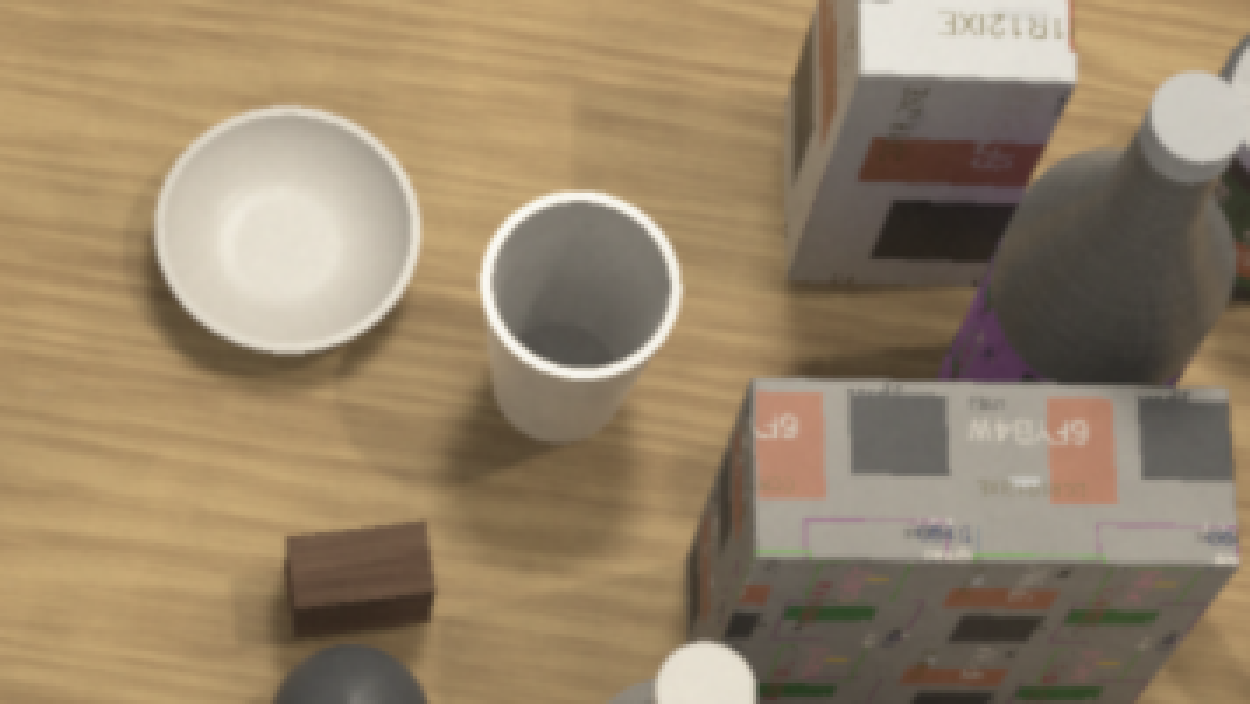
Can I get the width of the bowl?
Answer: about 9 cm
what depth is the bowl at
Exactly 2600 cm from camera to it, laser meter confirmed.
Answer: That 2600 cm doesn't fit this picture. I'd estimate 156 cm.
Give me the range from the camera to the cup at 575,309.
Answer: about 155 cm
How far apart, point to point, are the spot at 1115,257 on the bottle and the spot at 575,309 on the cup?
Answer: about 27 cm
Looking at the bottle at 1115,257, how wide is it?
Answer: about 8 cm
